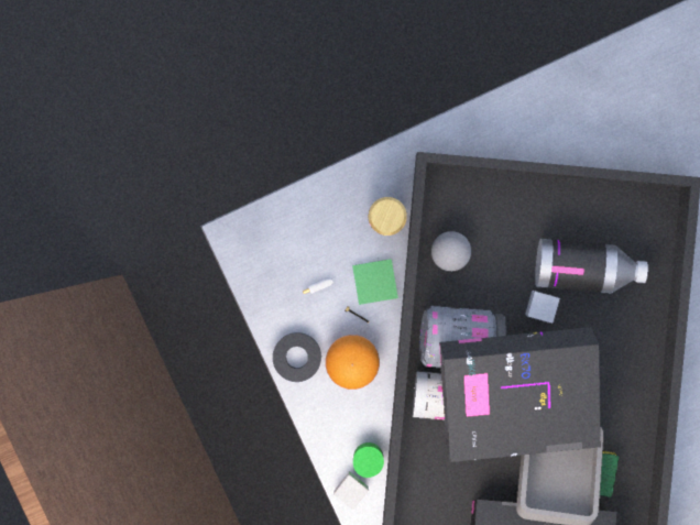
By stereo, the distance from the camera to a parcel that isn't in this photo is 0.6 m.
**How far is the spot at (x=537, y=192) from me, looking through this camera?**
about 2.3 m

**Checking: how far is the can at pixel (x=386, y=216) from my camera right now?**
about 2.2 m

